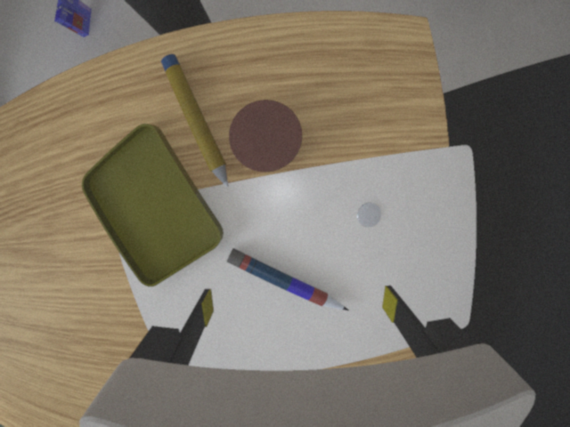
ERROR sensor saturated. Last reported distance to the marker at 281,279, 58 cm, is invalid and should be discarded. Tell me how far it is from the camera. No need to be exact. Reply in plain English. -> Looks like 27 cm.
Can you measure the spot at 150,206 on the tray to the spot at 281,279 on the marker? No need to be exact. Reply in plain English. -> That's roughly 15 cm.
